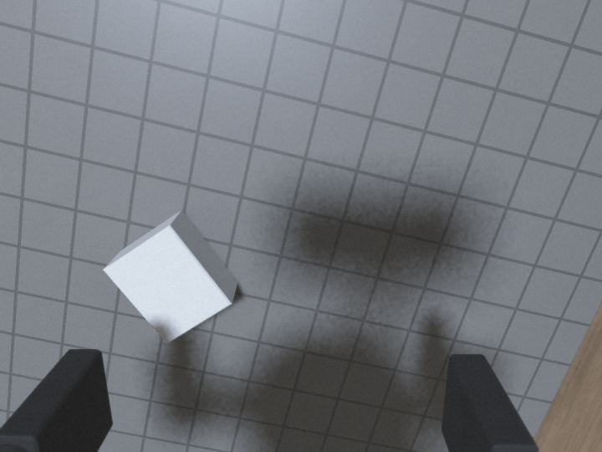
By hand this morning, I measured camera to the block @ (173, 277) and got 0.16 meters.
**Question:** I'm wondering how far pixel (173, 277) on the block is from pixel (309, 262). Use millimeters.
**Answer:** 50mm

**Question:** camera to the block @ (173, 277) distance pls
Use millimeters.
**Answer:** Depth: 160mm.

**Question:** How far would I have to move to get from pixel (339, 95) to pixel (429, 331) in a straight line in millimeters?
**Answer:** Straight line: 98mm.

